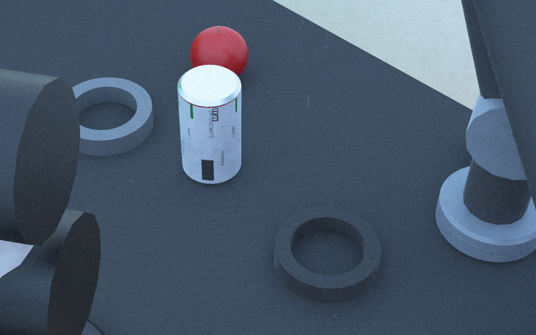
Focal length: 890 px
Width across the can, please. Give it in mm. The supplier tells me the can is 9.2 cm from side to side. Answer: 92 mm
